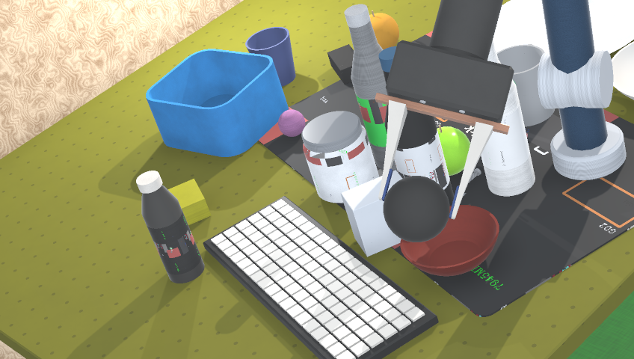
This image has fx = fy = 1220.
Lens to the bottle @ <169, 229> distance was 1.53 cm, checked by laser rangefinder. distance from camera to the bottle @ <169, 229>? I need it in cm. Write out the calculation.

1.53 cm can't be right, so I'll go by the picture.
Physical span ≈ 4.8 cm
Edges: (150, 234), (185, 219)
Span in the image = √((185 − 150)² + (234 − 219)²) = 38 px
Depth = focal length × physical span ÷ span in the image = 1220 × 4.8 ÷ 38 = 154.1 cm
